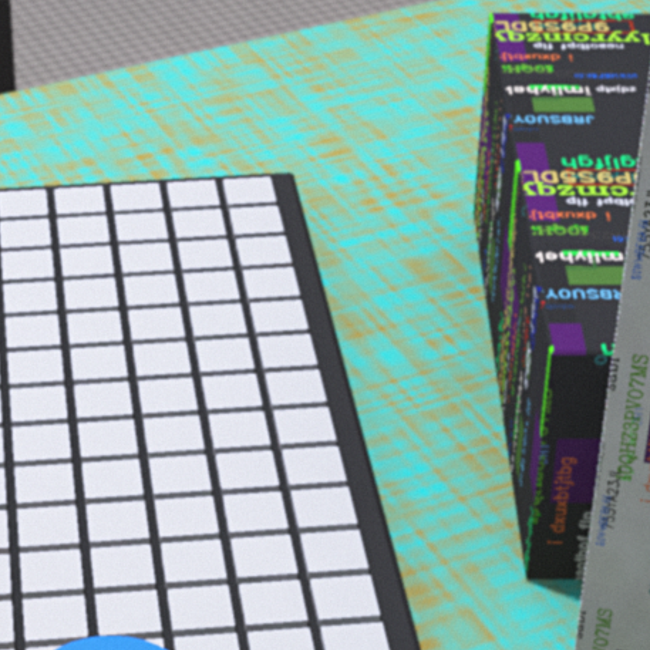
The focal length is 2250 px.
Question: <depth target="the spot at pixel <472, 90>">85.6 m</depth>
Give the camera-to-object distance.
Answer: It looks closer to 85.6 cm, so I'd double-check that 85.6 m.

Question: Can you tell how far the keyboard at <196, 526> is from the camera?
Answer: 60.9 cm.

